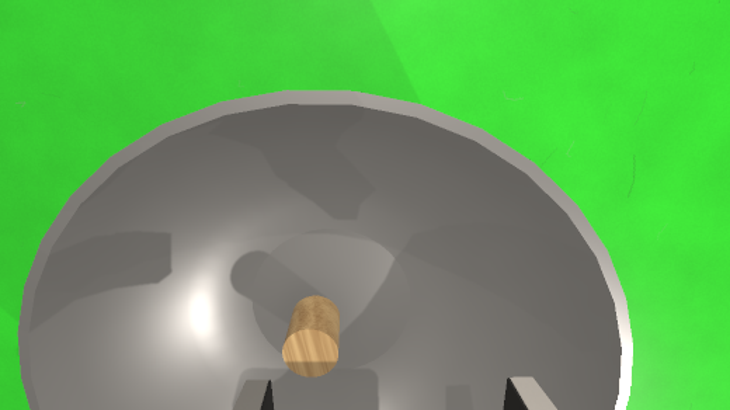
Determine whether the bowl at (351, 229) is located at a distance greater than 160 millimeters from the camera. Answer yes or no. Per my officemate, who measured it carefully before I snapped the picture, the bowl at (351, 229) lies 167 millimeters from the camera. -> yes
